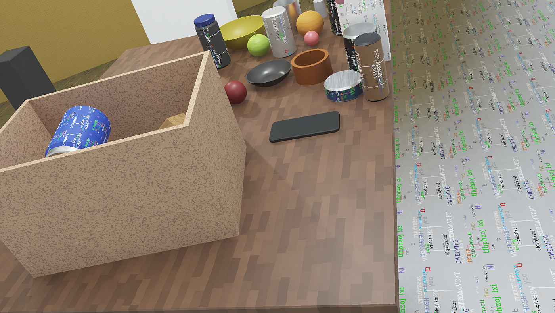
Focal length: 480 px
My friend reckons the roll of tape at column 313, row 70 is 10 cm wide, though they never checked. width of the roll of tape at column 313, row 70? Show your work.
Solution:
Depth ~ 113.0 cm
Endpoints: (294, 72), (330, 62)
Apparent span = sqrt((330 - 294)**2 + (72 - 62)**2) = 37 px
Physical span = depth * apparent span / focal length = 113.0 * 37 / 480 = 8.7 cm
